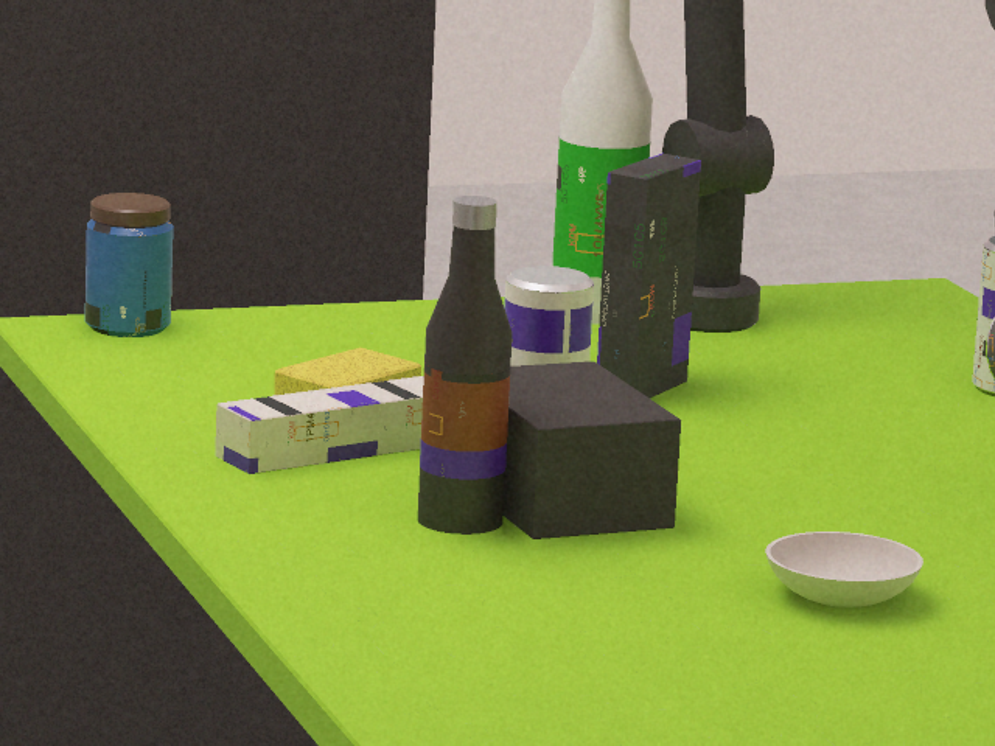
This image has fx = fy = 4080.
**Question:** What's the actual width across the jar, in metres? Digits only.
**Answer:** 0.07

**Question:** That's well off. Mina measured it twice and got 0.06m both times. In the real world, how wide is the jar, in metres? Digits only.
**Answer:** 0.06

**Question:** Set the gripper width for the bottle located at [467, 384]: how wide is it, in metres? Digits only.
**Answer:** 0.05

